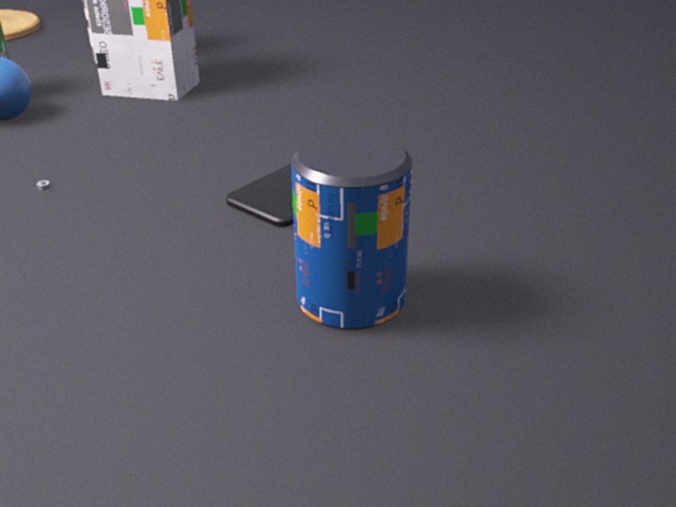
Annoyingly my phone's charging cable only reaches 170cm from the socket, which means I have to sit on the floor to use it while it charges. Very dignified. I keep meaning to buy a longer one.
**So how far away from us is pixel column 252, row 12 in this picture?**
119.8cm

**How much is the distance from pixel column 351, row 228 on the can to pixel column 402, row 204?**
3.6cm

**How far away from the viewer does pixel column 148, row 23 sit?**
80.3cm

